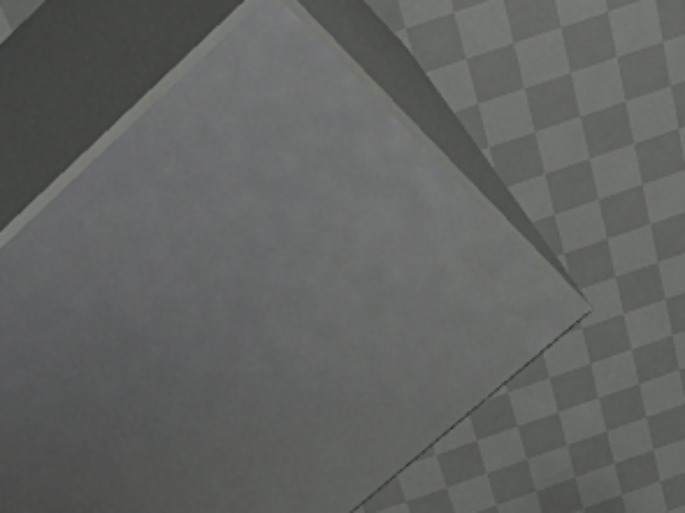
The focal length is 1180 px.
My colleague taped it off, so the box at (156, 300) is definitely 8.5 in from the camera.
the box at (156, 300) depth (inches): 8.5
